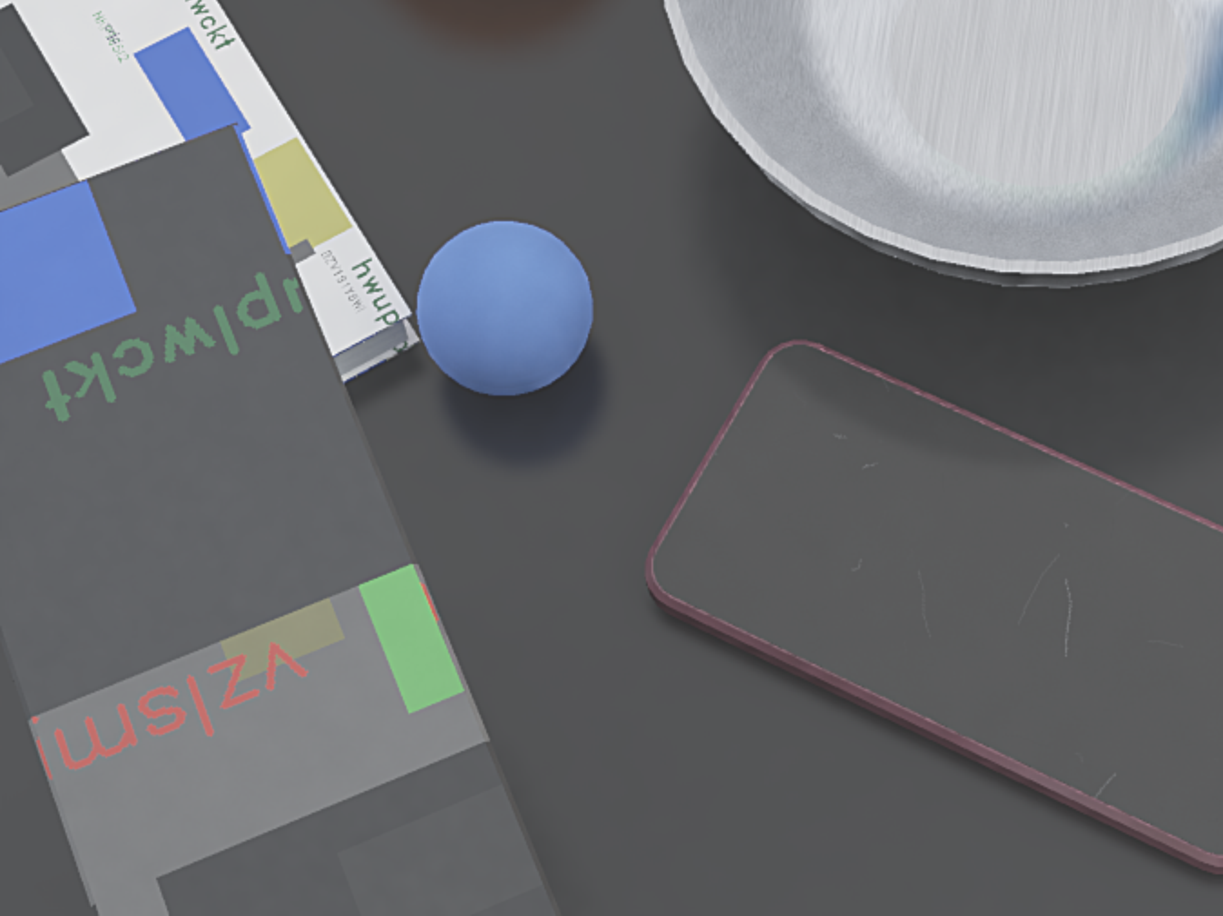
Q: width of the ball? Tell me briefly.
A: Somewhere near 3.9 centimeters.
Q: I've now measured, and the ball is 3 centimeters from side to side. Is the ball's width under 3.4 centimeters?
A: yep
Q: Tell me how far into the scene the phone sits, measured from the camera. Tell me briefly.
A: Depth: 57.3 centimeters.
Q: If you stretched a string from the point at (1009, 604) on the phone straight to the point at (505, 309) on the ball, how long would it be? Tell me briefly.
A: It comes to 10 centimeters.
